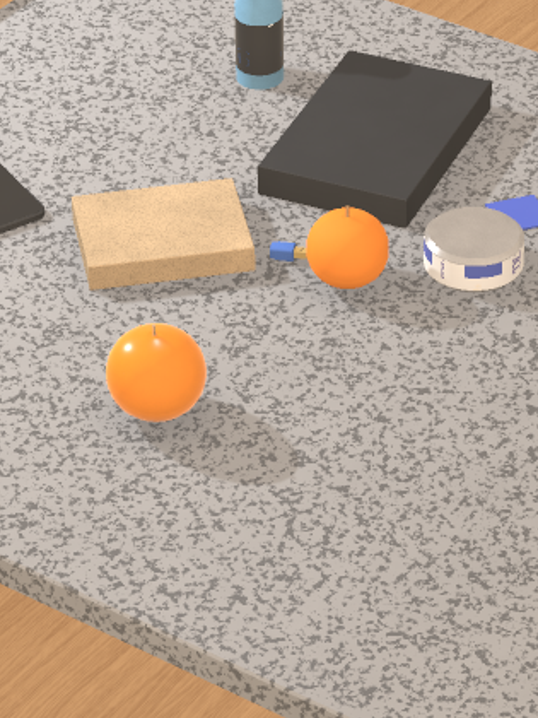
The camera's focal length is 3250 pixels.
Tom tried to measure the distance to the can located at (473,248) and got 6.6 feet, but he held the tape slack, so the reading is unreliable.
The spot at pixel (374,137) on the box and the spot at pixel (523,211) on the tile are 0.5 feet apart.
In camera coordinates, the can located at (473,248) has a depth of 9 feet.
